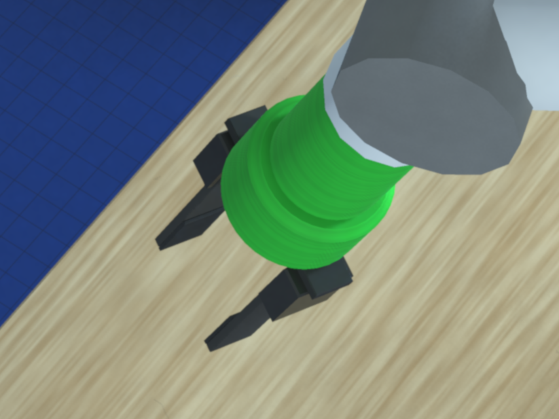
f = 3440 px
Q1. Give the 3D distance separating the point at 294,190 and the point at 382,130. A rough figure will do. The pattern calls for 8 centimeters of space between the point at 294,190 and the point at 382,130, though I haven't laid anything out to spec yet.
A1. about 11 centimeters

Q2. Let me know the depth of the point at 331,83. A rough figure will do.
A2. about 140 centimeters

